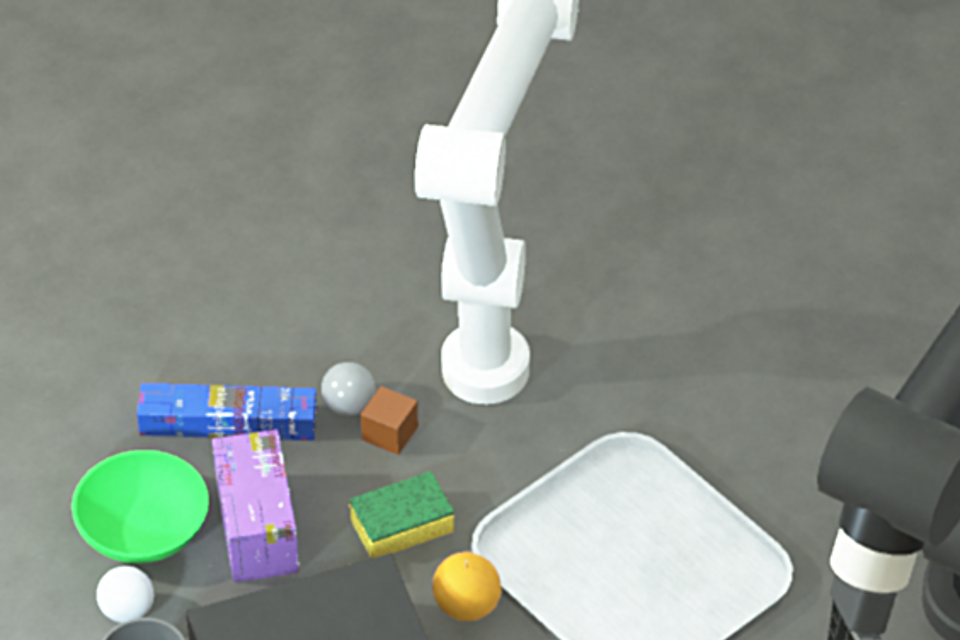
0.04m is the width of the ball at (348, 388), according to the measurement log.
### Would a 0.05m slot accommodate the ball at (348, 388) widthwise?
Yes.

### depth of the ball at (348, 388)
3.29m.

